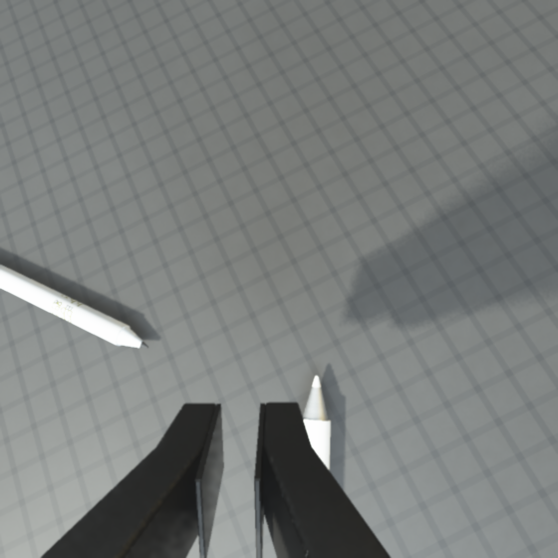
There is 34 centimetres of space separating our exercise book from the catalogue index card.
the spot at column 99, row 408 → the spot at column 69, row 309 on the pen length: 4 centimetres.
